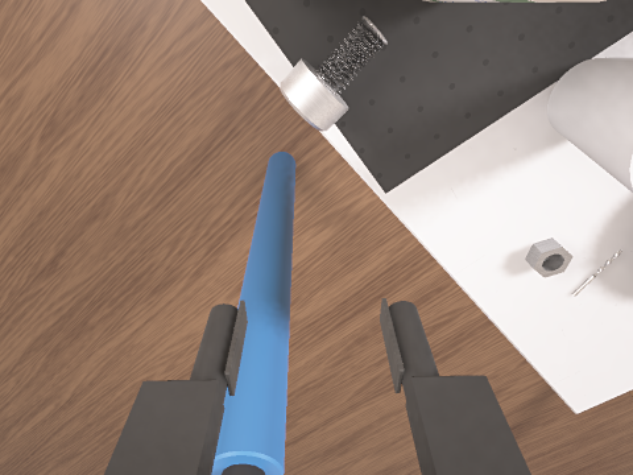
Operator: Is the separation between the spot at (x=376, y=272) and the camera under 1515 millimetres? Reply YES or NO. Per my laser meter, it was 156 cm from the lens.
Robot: NO
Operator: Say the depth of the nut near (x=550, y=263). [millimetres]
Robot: 321 millimetres
